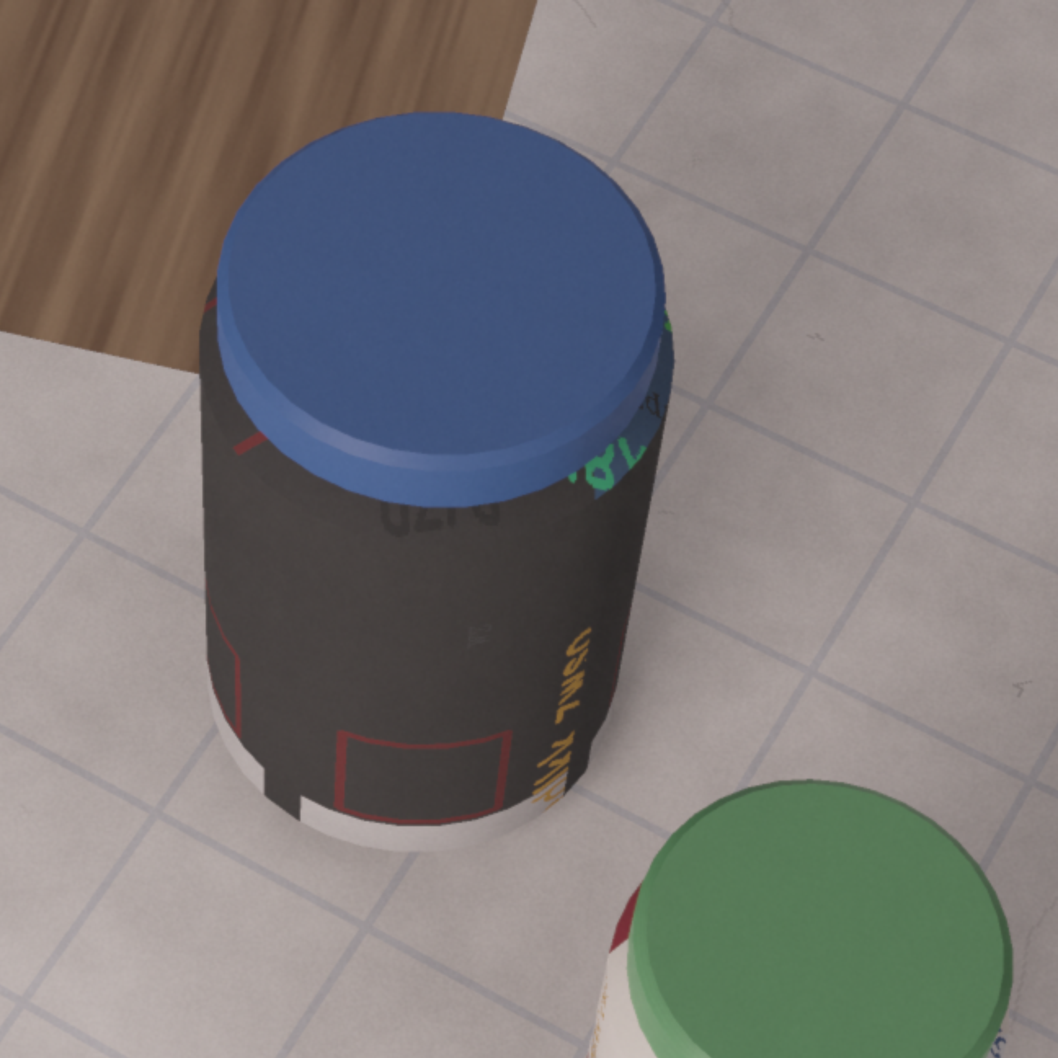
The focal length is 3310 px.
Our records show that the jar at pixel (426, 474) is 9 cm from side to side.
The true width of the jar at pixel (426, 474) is 9 cm.
